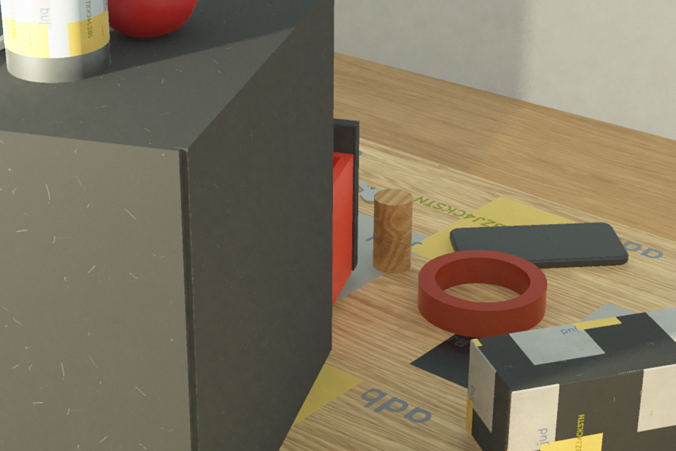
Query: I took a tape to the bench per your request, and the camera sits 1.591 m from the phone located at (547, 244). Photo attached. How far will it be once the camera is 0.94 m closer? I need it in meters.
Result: It works out to 0.651 m.
